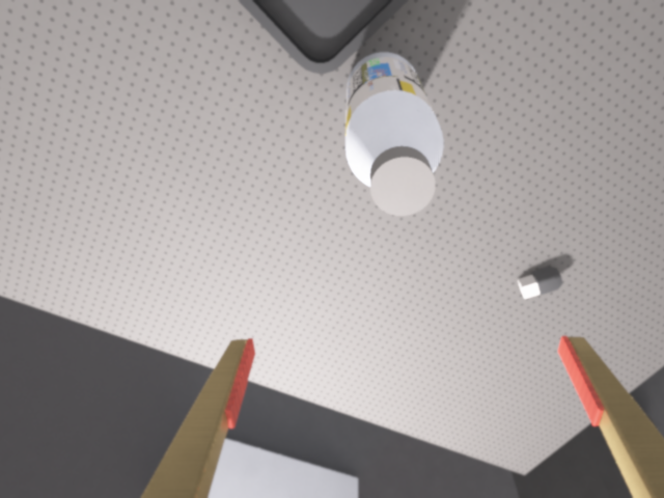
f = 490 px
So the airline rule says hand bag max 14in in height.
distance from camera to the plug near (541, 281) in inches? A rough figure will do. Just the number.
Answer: 17
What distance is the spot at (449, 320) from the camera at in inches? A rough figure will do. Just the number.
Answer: 19
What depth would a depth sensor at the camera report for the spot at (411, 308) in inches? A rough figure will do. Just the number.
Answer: 18
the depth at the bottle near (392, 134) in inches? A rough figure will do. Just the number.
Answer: 9
